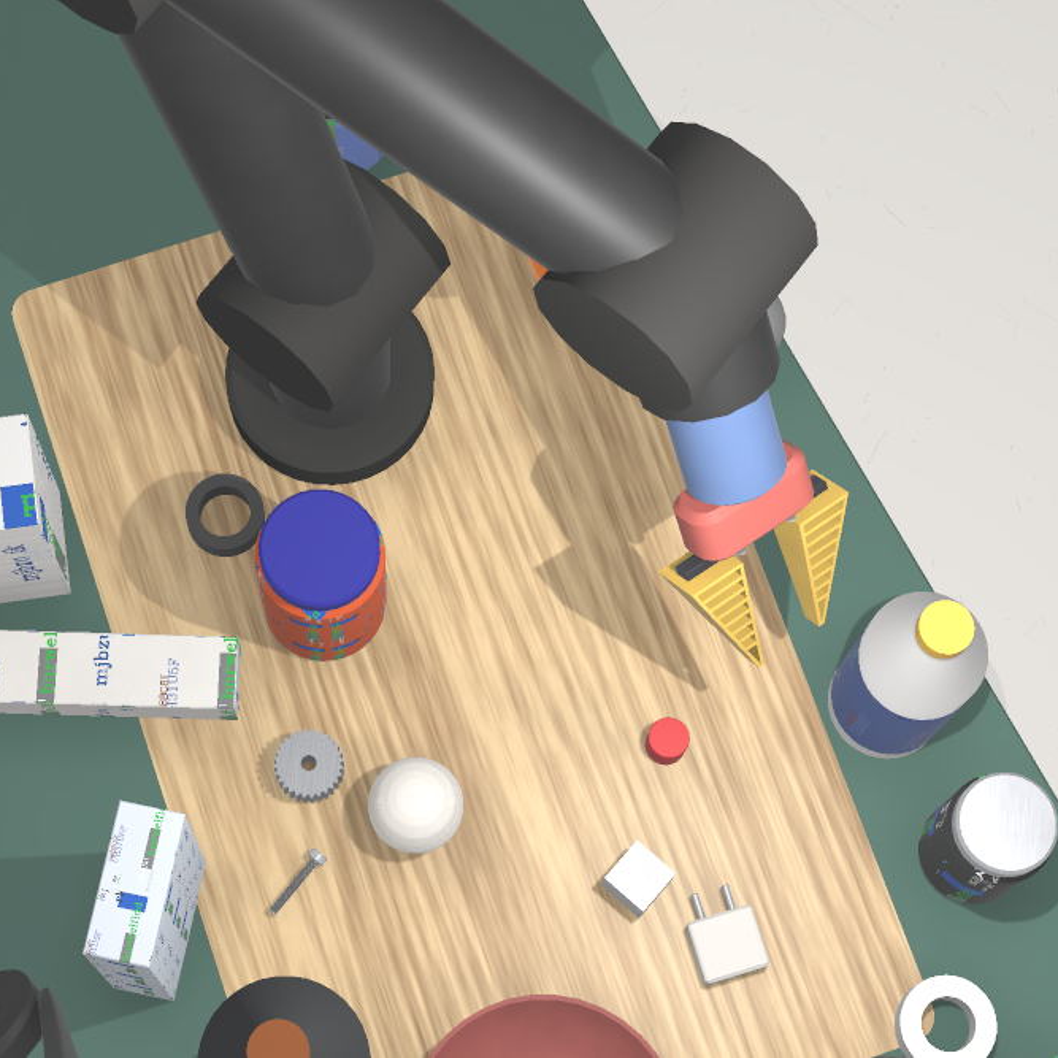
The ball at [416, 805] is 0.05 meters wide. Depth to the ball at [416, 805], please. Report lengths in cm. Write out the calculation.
True size = 5.0 cm (as stated)
Edges: (368, 805), (462, 805)
Size in pixels = 462 - 368 = 94 px
Focal length ~ 2820 px
Distance = focal length * true size / size in pixels = 2820 * 5.0 / 94 = 150.0 cm
